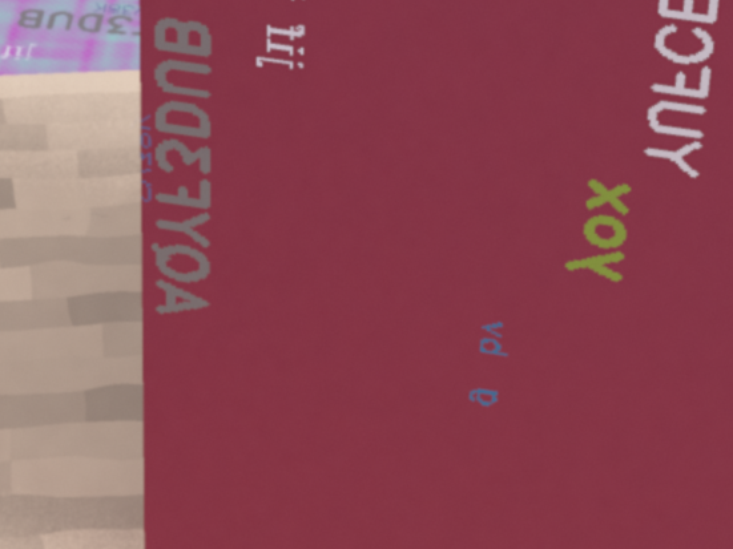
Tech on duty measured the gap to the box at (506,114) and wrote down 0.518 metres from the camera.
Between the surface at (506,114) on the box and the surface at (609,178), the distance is 0.019 metres.
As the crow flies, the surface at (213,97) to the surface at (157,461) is 0.079 metres.
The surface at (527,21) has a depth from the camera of 0.507 metres.
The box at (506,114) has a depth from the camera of 0.518 metres.
